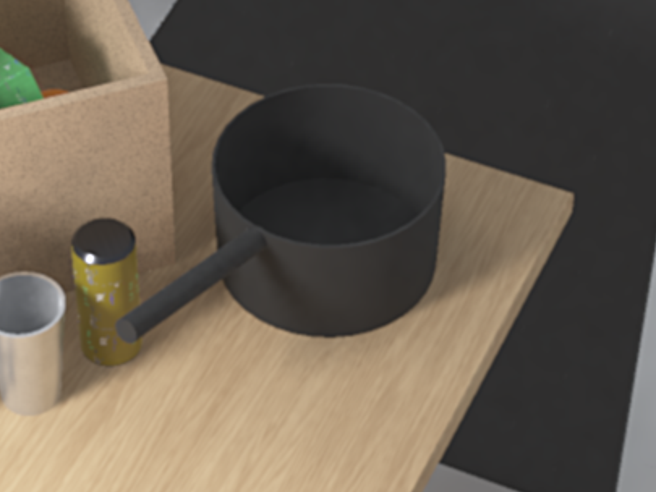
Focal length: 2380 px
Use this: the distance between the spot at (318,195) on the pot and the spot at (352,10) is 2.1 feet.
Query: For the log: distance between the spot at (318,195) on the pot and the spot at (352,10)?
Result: 2.1 feet
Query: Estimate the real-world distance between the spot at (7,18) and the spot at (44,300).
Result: 1.6 feet
